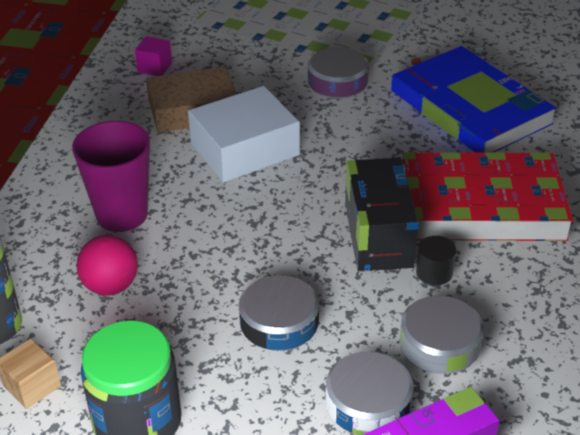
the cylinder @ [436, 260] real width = 4 cm
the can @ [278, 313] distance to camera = 107 cm
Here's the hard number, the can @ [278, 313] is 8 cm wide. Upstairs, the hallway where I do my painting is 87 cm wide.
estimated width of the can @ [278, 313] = 8 cm
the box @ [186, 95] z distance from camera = 133 cm
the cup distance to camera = 112 cm
